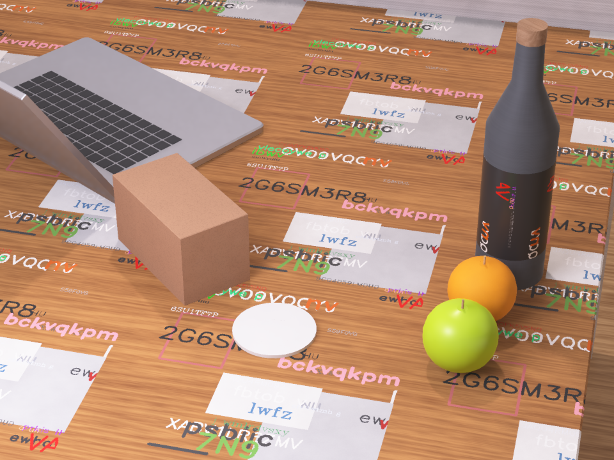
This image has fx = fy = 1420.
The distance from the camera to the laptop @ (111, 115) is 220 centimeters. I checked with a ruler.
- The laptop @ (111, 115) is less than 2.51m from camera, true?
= Yes
